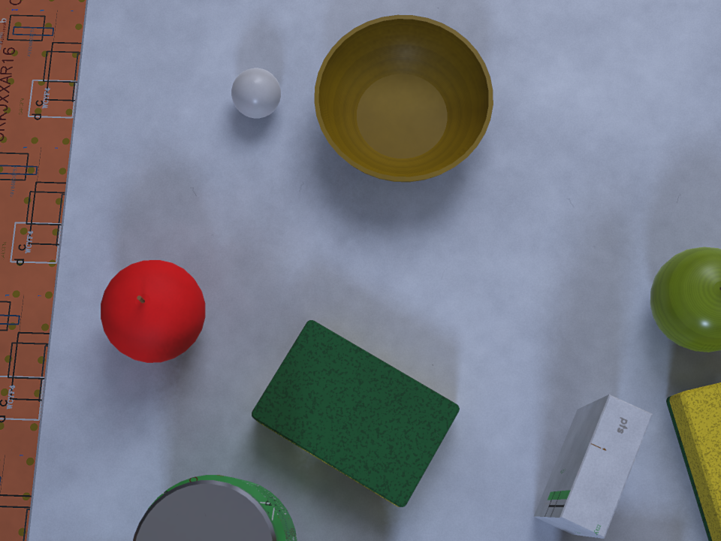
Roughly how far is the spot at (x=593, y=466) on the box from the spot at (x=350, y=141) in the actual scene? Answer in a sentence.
The 3D distance between the spot at (x=593, y=466) on the box and the spot at (x=350, y=141) comes to 26.8 centimeters.
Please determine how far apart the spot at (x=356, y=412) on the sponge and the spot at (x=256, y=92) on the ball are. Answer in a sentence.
Going straight from the spot at (x=356, y=412) on the sponge to the spot at (x=256, y=92) on the ball covers 22.1 centimeters.
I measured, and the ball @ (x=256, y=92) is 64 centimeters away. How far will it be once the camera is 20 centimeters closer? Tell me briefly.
Going by the figure you gave, it's 44 centimeters.
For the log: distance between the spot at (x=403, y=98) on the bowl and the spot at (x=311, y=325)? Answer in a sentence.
A straight line from the spot at (x=403, y=98) on the bowl to the spot at (x=311, y=325) would be 17.6 centimeters long.
